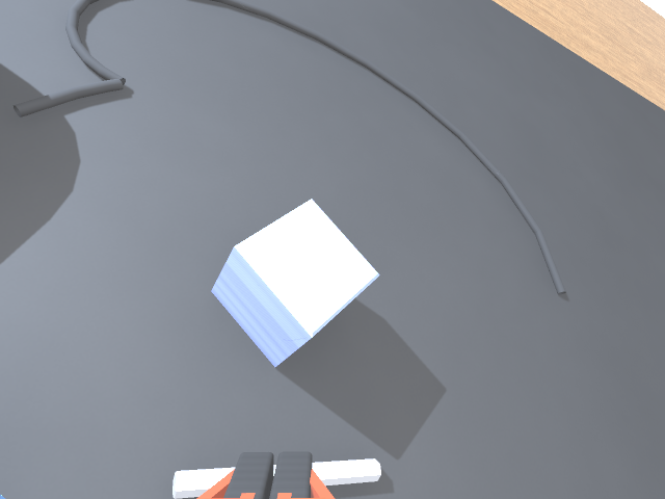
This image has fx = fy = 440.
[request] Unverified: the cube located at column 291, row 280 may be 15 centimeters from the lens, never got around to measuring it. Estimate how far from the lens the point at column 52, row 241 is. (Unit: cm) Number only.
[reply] 11.8
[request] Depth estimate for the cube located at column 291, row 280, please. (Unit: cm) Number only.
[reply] 10.9
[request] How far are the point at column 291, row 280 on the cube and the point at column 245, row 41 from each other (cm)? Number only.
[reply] 13.1
